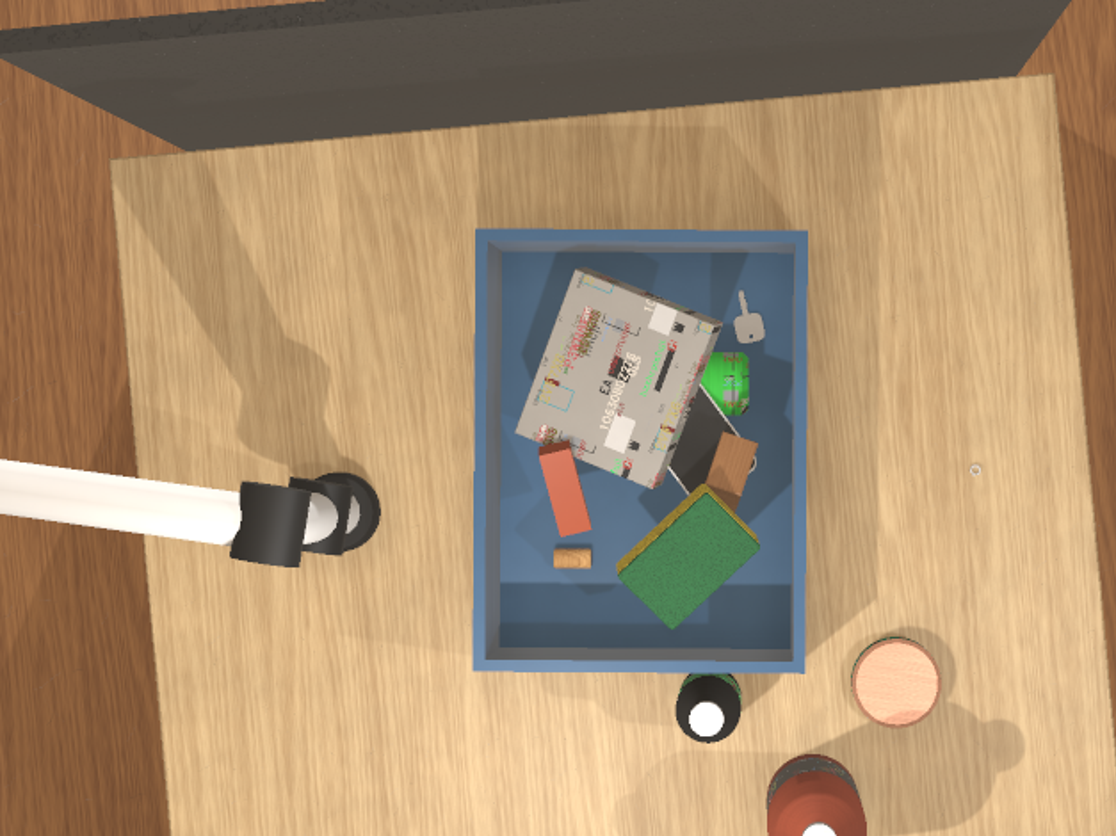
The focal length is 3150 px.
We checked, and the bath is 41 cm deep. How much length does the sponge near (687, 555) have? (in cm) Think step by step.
Depth ≈ 285.5 cm
Edges: (642, 599), (734, 513)
Size in the image = √((734 - 642)² + (599 - 513)²) = 126 px
Physical size = depth · size in the image / focal length = 285.5 · 126 / 3150 = 11.4 cm
